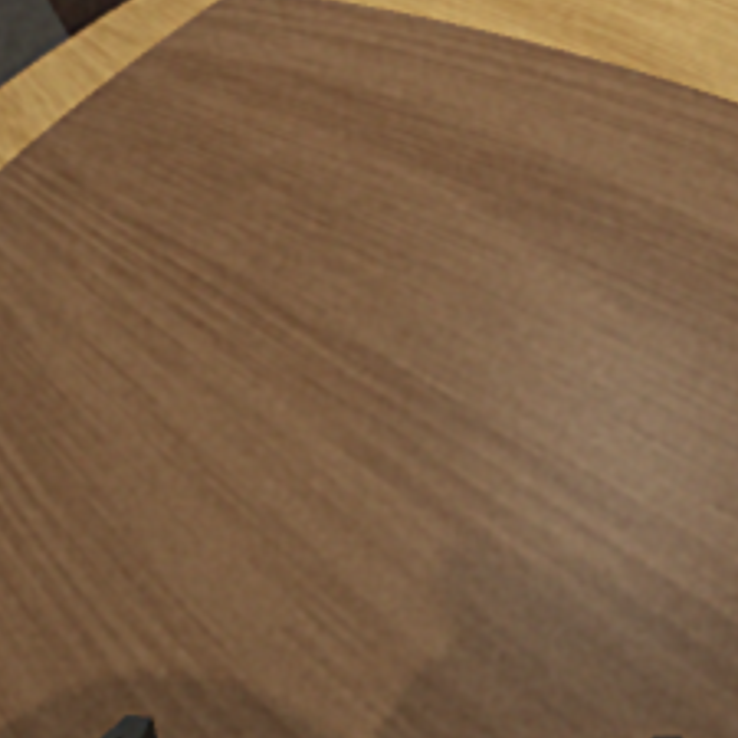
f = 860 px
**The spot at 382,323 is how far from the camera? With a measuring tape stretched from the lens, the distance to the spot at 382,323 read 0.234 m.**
0.234 m

